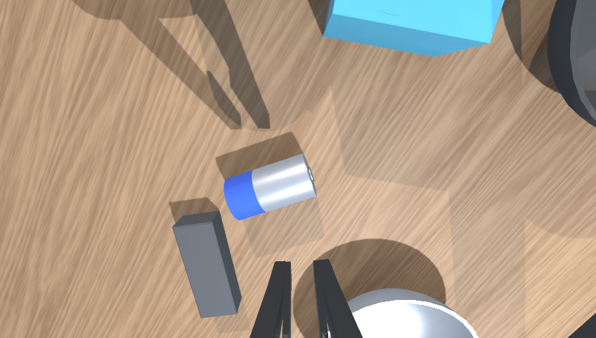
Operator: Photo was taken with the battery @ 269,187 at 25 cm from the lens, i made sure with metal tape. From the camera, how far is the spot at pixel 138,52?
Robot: 25.9 cm.
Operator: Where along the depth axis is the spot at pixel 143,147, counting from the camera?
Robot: 28.5 cm.
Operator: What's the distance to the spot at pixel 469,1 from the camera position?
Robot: 17.4 cm.
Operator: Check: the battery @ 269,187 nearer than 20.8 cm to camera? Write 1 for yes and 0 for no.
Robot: 0
